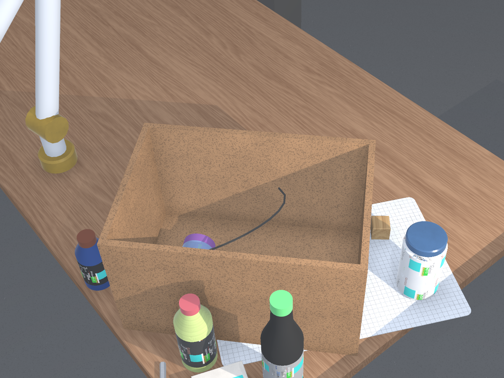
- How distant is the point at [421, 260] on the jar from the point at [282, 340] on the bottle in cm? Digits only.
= 28.2
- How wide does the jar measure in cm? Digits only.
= 6.7
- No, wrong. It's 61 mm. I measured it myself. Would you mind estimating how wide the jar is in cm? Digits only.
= 6.1
